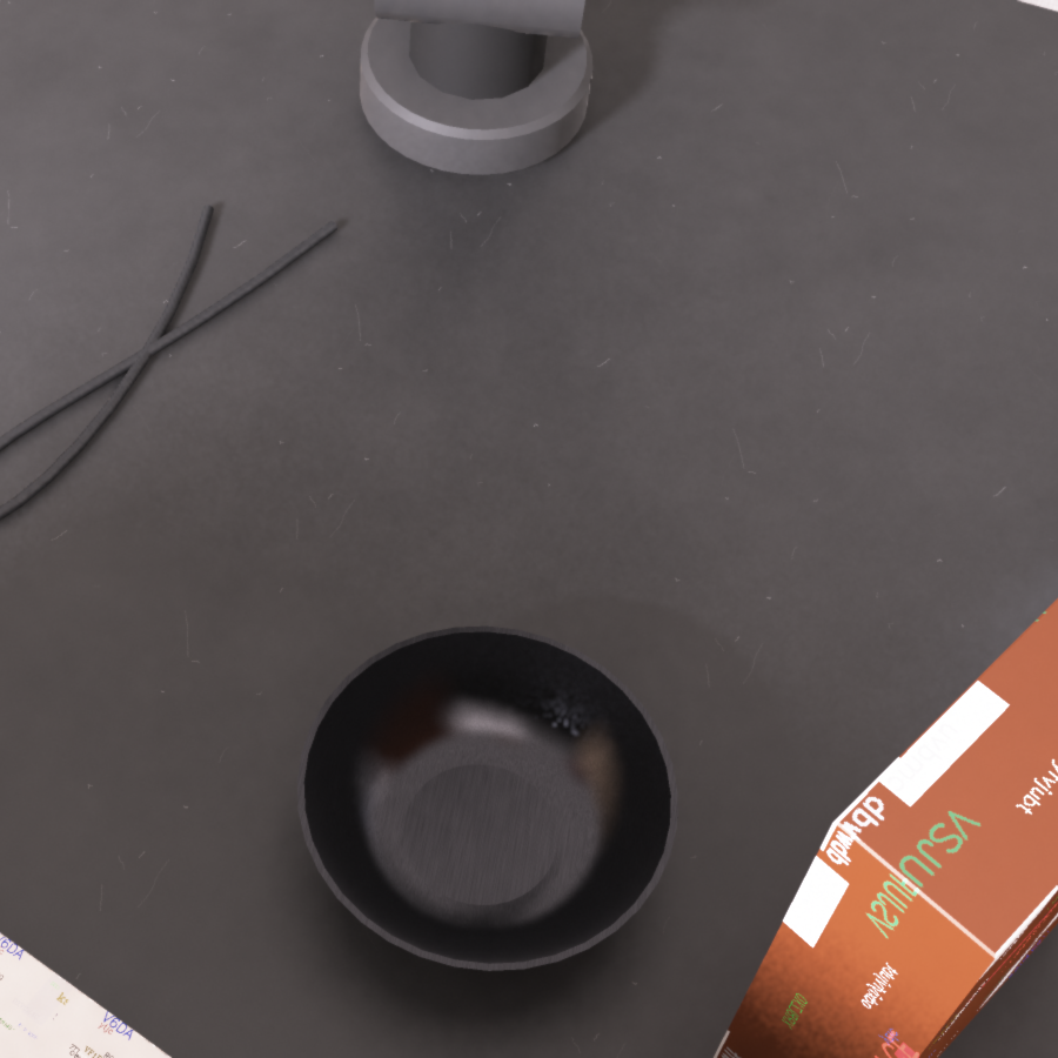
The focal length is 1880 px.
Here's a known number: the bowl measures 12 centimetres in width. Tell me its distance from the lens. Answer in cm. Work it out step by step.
Actual size ≈ 12.0 cm (as stated)
Edge pixels: (298, 798), (677, 798)
Apparent size = 677 - 298 = 379 px
Distance = focal length · actual size / apparent size = 1880 · 12.0 / 379 = 59.5 cm
